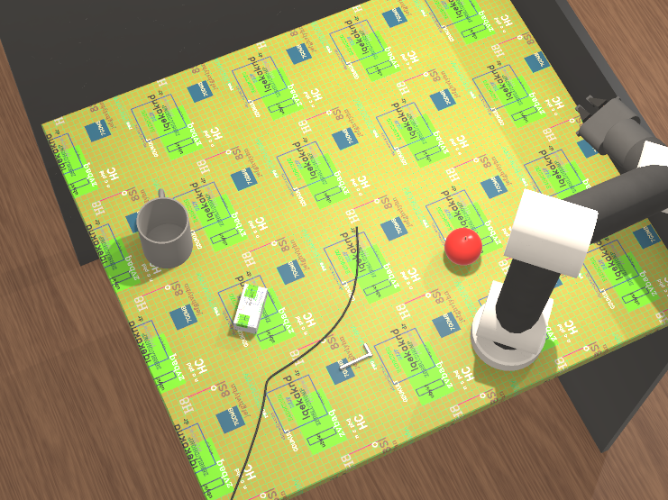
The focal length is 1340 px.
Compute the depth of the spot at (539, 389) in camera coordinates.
332 centimetres

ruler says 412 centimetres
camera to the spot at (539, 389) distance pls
412 centimetres

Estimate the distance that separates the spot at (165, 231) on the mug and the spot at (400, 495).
133 centimetres

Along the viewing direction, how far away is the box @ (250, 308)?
294 centimetres

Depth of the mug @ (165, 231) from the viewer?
305 centimetres

